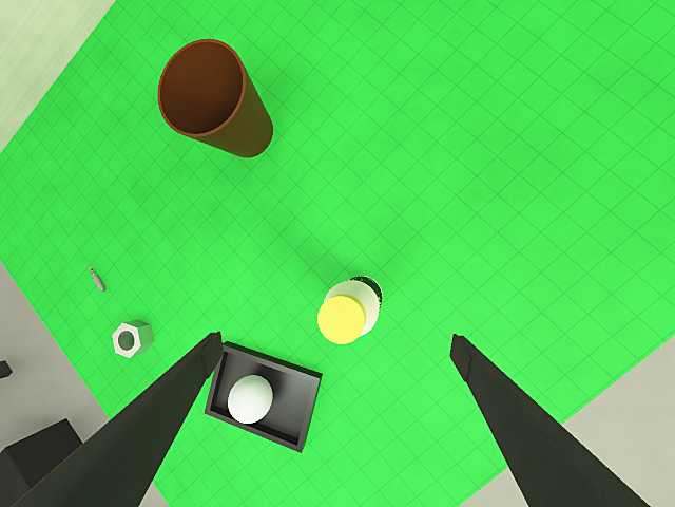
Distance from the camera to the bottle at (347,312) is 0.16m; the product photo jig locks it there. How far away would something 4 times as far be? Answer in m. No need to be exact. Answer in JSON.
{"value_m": 0.64}
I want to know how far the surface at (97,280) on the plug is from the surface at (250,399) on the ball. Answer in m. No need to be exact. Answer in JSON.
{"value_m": 0.25}
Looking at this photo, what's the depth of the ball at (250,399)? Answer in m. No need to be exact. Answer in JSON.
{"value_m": 0.26}
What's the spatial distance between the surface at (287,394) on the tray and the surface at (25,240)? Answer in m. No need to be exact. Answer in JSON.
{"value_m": 0.41}
